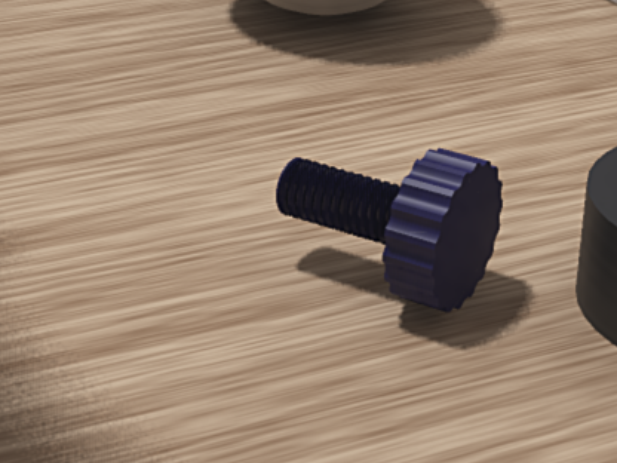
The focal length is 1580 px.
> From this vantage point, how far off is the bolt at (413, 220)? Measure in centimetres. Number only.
23.2
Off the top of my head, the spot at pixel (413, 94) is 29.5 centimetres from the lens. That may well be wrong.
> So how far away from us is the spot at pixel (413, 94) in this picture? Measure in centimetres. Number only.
31.8
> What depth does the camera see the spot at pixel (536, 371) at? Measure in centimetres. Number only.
22.9
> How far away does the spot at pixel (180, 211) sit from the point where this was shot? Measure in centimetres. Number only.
27.2
